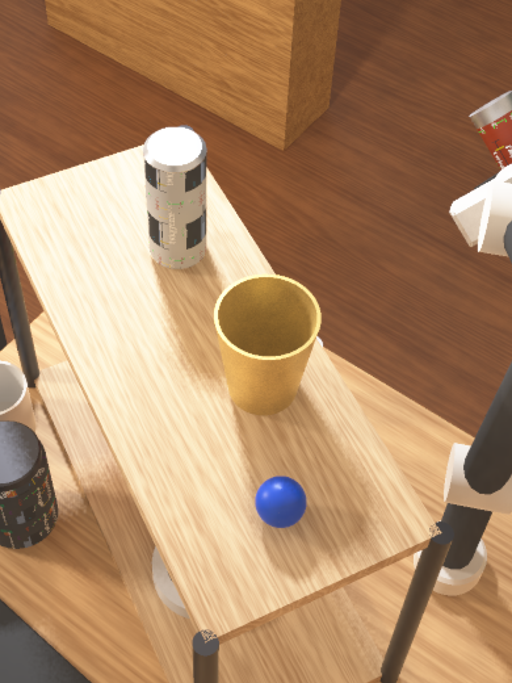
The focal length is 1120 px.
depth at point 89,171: 1093 millimeters.
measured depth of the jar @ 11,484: 1101 millimeters.
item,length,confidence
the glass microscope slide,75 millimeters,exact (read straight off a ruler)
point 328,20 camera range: 2290 millimeters.
